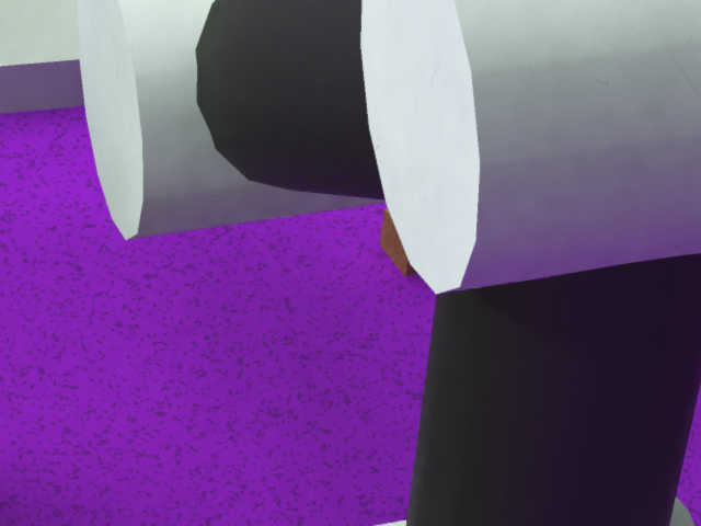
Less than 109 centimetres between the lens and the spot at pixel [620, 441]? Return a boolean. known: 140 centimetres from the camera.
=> false
